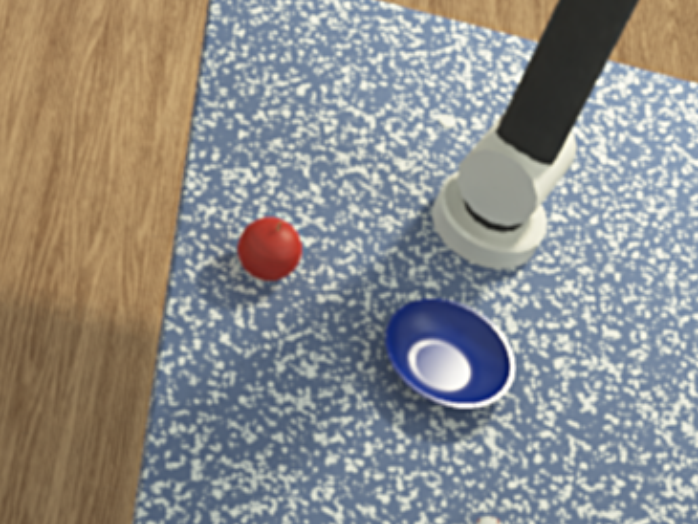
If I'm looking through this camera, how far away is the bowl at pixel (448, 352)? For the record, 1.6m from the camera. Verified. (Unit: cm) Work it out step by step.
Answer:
Distance from the camera ≈ 160.0 cm (given)
So the depth is 160.0 cm.
